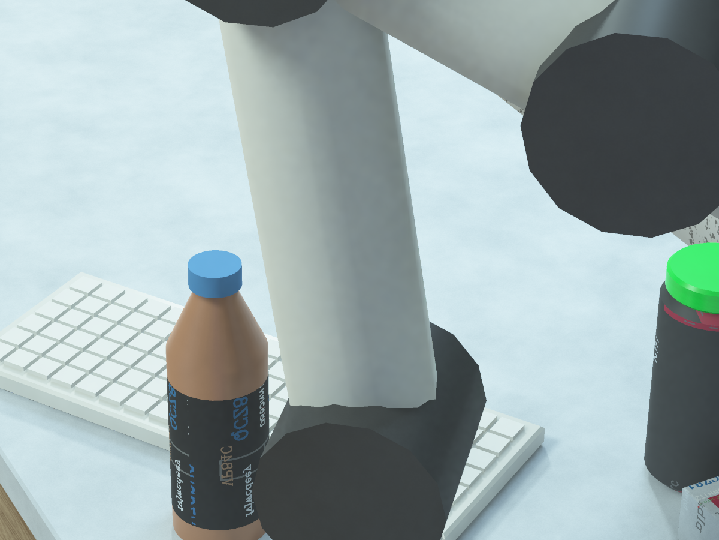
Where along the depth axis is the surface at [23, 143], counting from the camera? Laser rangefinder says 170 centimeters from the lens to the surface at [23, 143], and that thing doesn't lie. 170 centimeters
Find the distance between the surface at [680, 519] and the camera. ~128.3 centimeters
